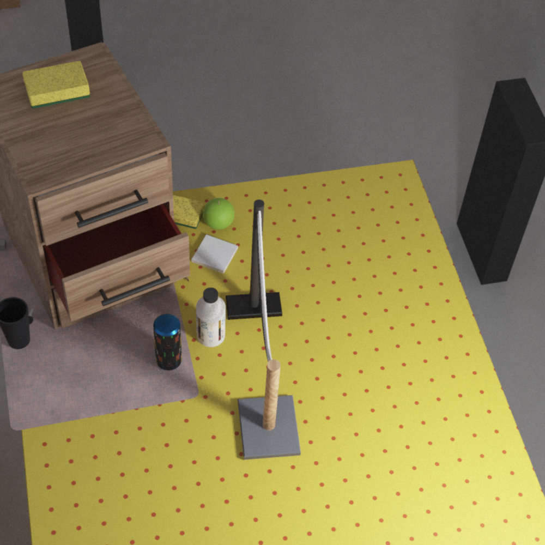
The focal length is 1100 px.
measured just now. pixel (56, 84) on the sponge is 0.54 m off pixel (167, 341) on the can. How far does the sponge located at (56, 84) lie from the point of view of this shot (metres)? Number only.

2.09

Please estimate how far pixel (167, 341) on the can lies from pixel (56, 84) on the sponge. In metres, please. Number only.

0.54

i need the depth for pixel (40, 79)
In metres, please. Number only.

2.1

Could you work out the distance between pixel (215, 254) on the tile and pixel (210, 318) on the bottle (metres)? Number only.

0.26

